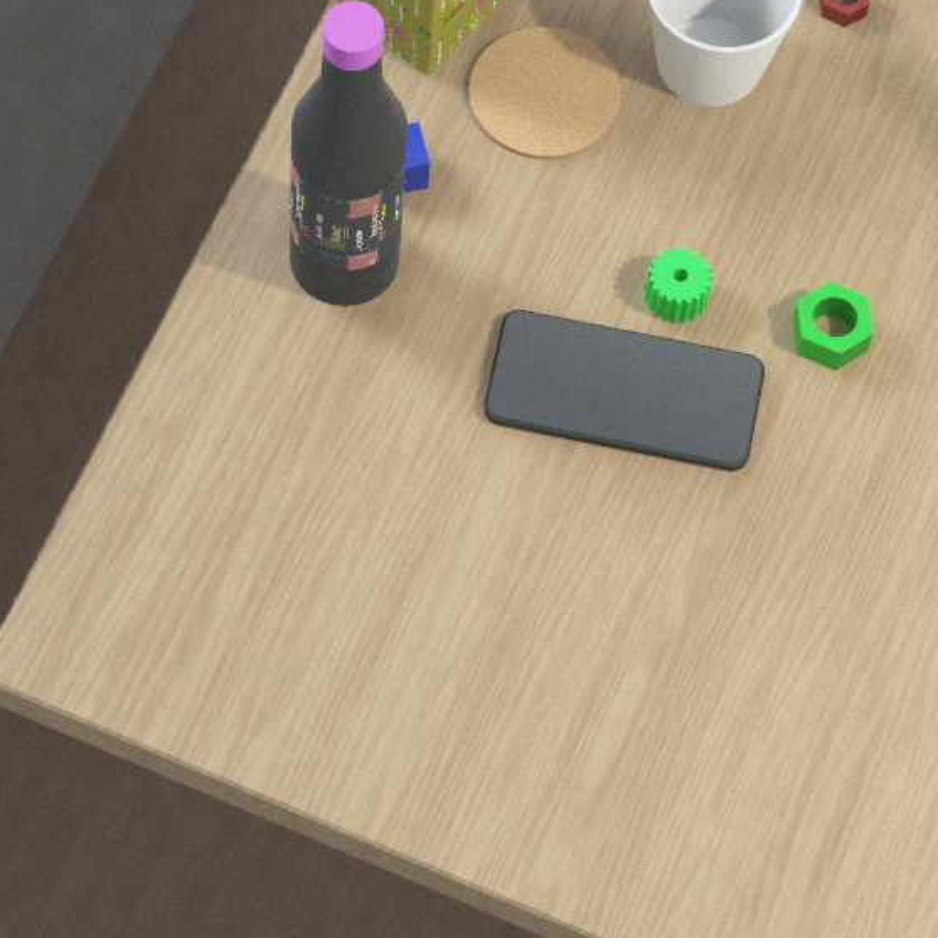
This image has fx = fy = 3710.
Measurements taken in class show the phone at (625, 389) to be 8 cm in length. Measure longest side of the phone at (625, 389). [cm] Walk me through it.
Physical span = 8.0 cm (as stated)
Answer: 8.0 cm
